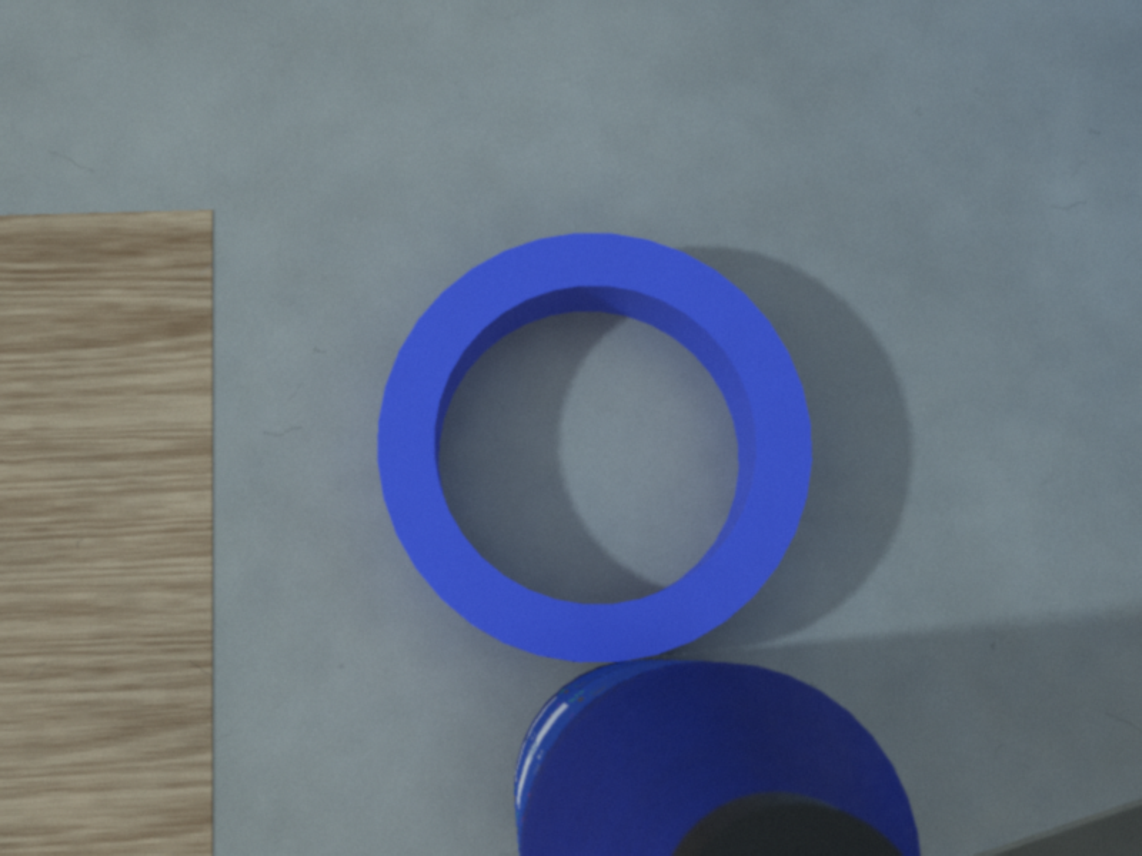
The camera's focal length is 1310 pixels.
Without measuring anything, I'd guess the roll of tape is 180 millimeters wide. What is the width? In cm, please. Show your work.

Depth ≈ 30.7 cm
Opposite edges: (379, 447), (810, 447)
Size in the image = 810 − 379 = 431 px
Physical size = depth × size in the image ÷ focal length = 30.7 × 431 ÷ 1310 = 10.1 cm
